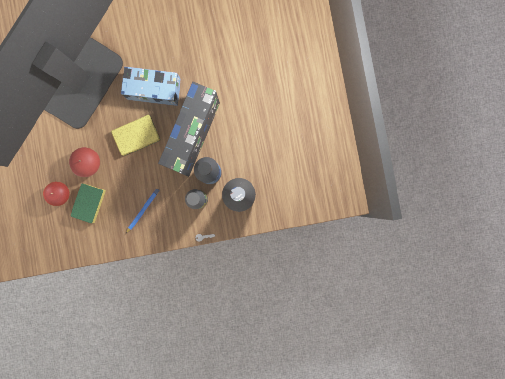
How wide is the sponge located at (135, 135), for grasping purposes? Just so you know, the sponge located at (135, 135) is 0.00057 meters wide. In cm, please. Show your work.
0.00057 meters can't be right, so I'll go by the picture.
Depth ≈ 150.8 cm
Edges: (130, 122), (141, 148)
Apparent span = √((141 − 130)² + (148 − 122)²) = 28 px
Focal length ≈ 600 px
Physical span = depth × apparent span / focal length = 150.8 × 28 / 600 = 7.0 cm
